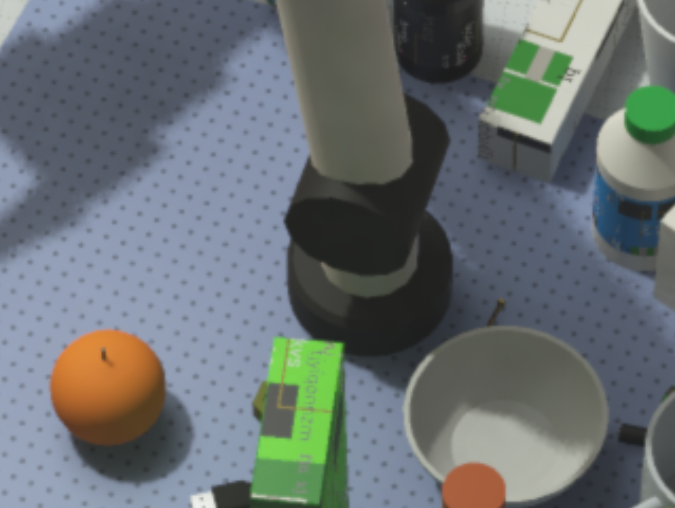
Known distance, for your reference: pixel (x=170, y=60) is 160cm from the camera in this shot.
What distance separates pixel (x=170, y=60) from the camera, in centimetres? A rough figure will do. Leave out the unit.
160
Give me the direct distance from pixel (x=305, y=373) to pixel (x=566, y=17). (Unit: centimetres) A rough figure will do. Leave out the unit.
28
